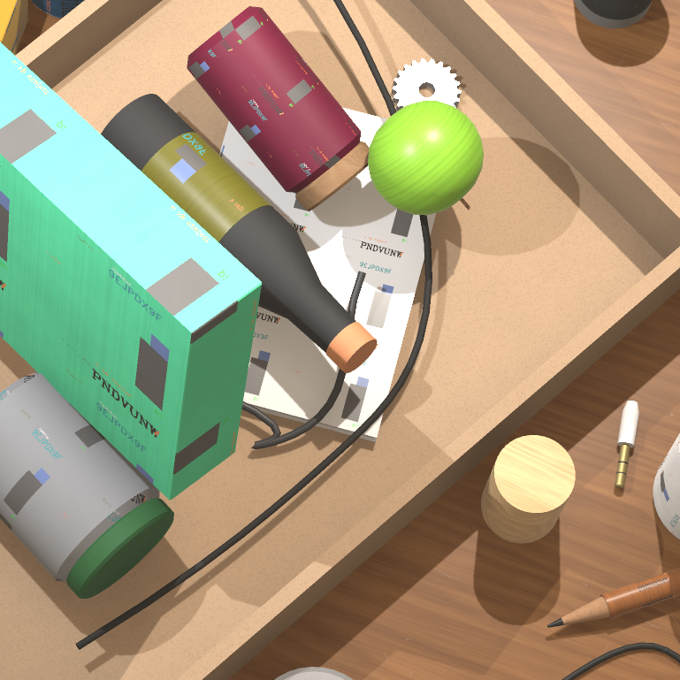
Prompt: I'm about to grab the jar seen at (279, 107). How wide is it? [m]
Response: 0.06

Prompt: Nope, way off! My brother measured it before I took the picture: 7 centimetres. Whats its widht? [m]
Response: 0.07

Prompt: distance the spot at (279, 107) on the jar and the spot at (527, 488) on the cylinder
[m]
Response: 0.33

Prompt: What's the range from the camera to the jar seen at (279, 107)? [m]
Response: 2.38

